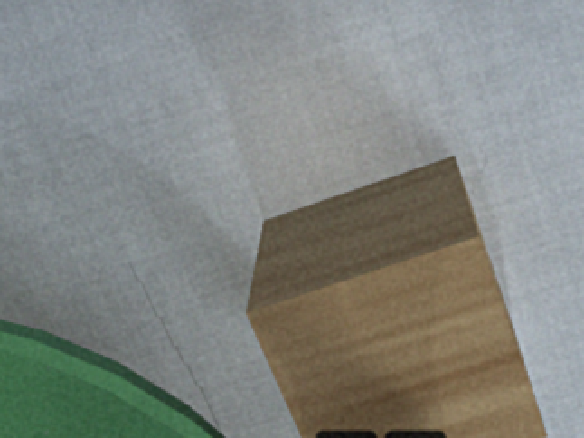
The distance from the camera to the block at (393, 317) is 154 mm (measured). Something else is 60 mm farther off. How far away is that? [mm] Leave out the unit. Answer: 214
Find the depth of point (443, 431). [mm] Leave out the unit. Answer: 161
